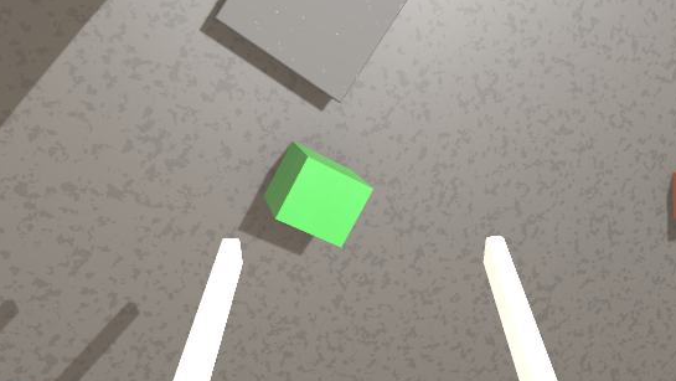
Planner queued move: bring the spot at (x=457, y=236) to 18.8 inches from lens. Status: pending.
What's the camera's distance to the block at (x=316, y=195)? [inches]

15.2 inches or so.

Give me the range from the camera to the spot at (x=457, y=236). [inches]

It's 19.1 inches away.

